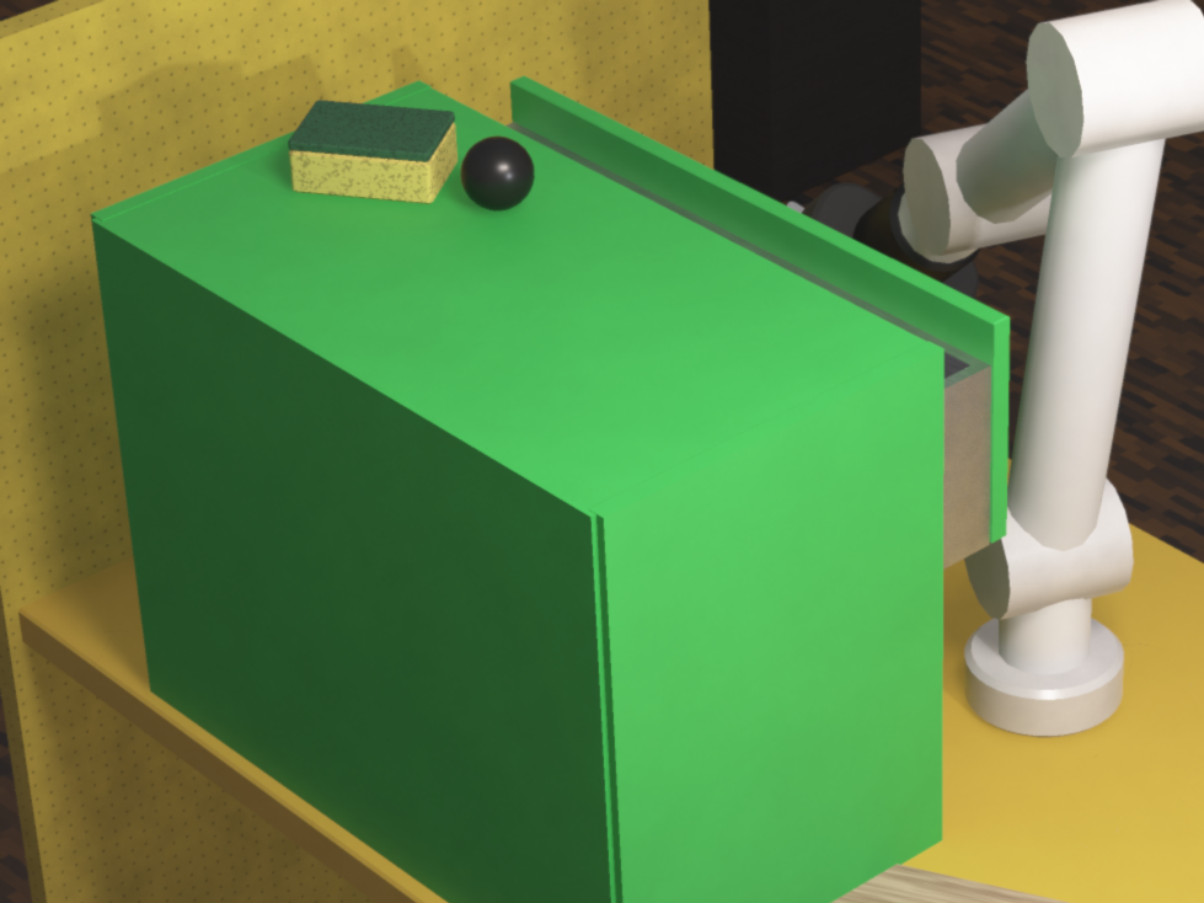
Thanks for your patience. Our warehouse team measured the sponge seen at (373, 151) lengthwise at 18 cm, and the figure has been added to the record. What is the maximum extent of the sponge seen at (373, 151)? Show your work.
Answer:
Real size = 18.0 cm, as given
No estimate is needed, so the answer is 18.0 cm.
